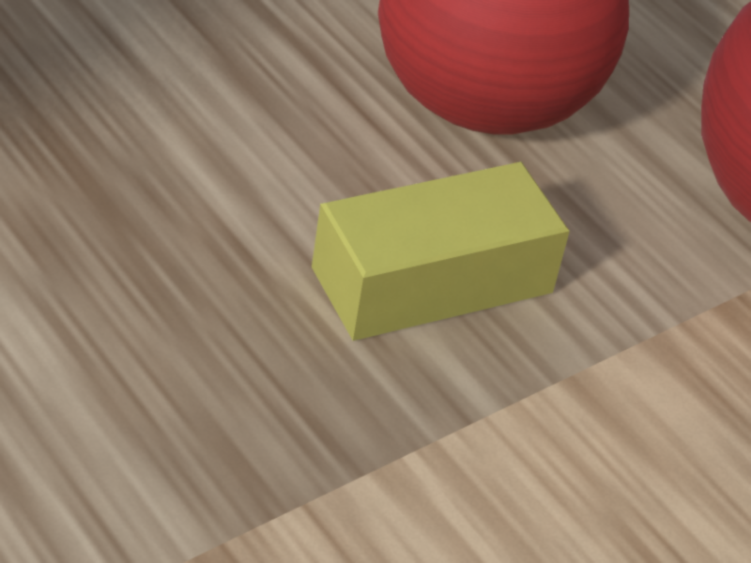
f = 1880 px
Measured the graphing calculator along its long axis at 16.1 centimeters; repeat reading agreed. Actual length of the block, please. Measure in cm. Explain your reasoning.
Depth ≈ 45.6 cm
Edges: (318, 276), (560, 218)
Span in the image = √((560 − 318)² + (276 − 218)²) = 249 px
True span = depth × span in the image ÷ focal length = 45.6 × 249 ÷ 1880 = 6.0 cm
